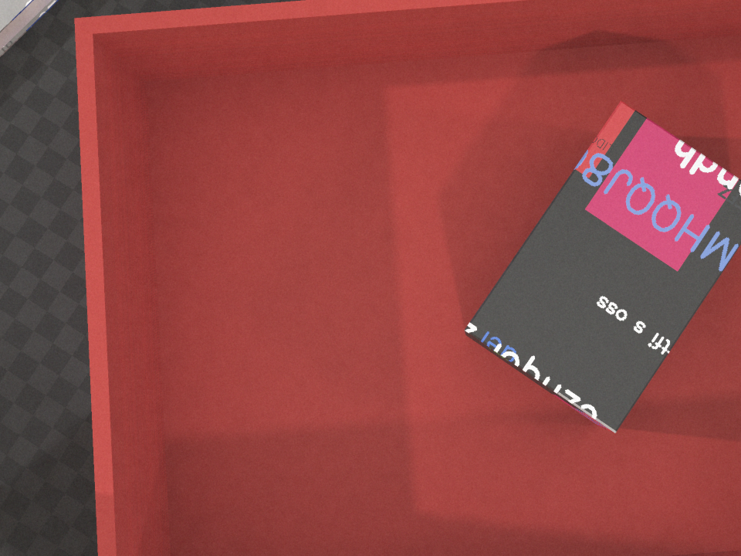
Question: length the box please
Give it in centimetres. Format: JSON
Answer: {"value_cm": 11.9}

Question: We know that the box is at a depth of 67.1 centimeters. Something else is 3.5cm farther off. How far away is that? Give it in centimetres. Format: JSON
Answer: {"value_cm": 70.6}

